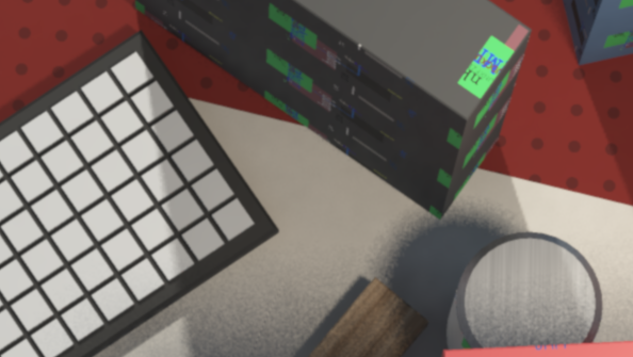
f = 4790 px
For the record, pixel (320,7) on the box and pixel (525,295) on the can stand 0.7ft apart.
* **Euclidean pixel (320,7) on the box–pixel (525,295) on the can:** 0.7ft
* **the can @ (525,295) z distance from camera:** 7.5ft
